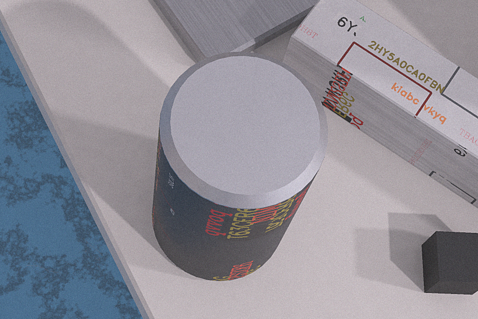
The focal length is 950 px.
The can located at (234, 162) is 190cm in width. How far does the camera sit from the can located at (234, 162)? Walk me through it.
190cm can't be right, so I'll go by the picture.
Actual size ≈ 6.5 cm
Edges: (156, 160), (316, 173)
Size in pixels = √((316 − 156)² + (173 − 160)²) = 161 px
Depth = focal length × actual size / size in pixels = 950 × 6.5 / 161 = 38.4 cm
